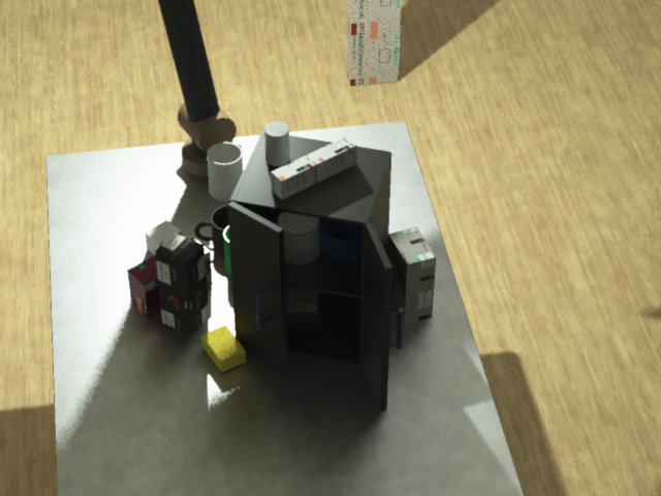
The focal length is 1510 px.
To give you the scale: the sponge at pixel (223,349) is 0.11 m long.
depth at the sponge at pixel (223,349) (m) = 3.56
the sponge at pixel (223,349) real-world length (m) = 0.11
